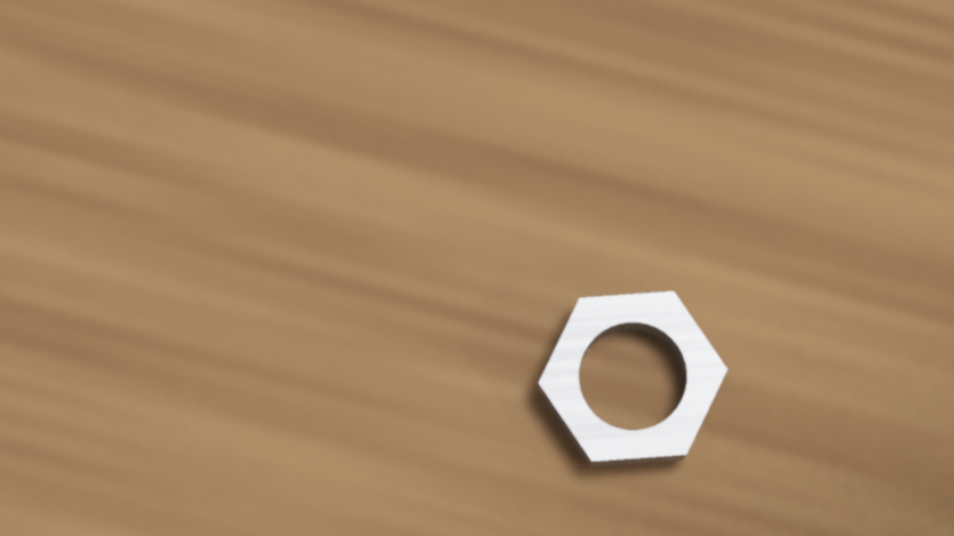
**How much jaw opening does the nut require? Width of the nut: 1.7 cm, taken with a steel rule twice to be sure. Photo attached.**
1.7 cm

